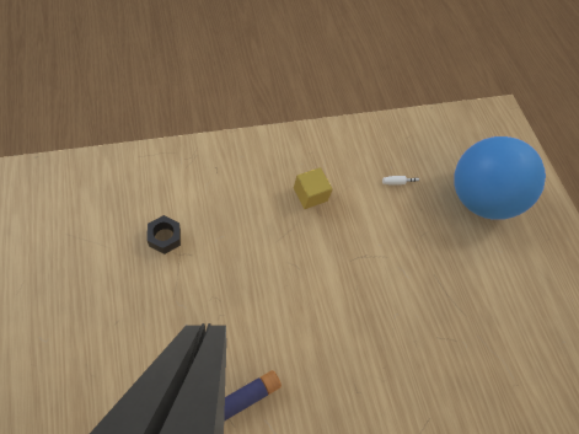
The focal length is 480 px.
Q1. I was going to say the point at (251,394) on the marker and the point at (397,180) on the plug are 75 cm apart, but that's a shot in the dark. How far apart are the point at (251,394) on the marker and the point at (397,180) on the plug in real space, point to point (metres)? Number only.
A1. 0.23

